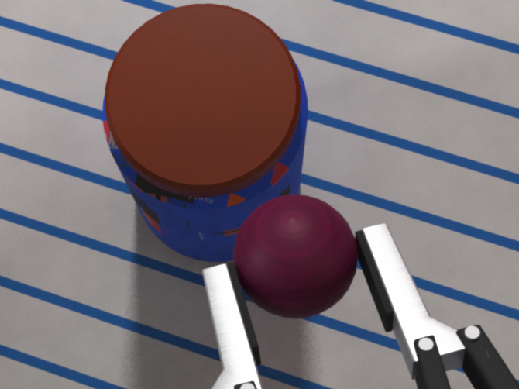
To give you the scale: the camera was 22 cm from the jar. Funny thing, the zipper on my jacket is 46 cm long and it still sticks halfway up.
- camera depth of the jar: 22 cm
